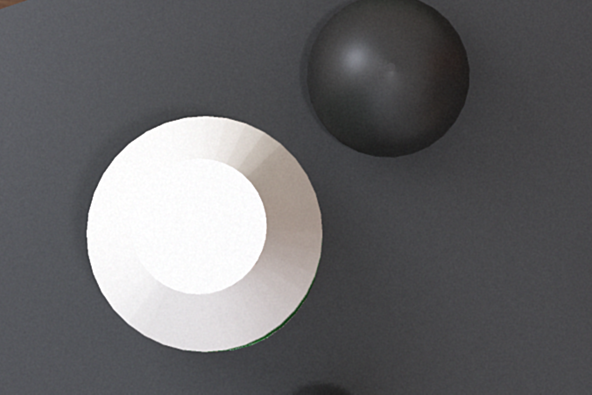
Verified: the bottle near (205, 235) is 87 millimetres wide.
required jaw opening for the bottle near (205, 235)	87 millimetres
